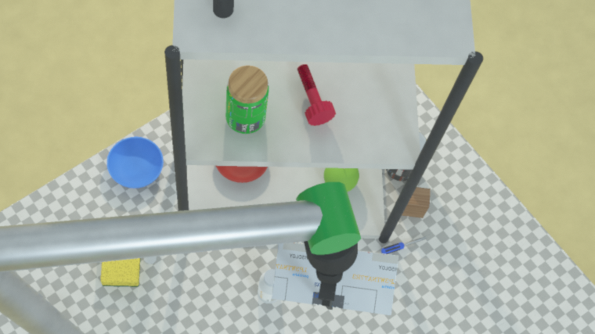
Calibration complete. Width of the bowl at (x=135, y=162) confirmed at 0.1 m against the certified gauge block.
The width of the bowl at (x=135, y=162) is 0.1 m.
